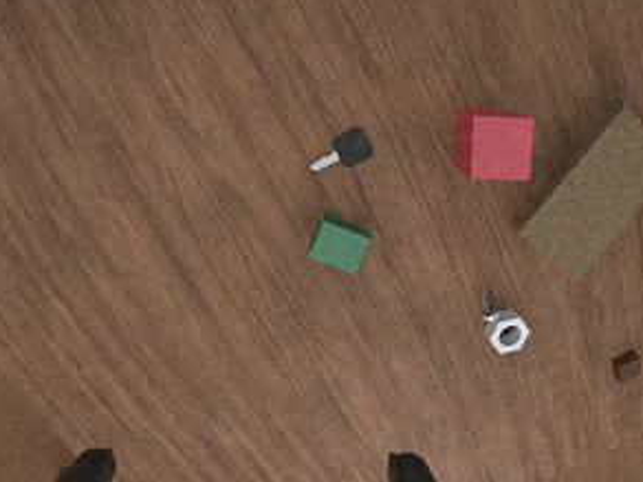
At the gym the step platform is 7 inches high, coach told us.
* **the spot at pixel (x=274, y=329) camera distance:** 16 inches.
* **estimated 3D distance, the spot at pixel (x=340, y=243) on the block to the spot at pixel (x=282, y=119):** 4 inches.
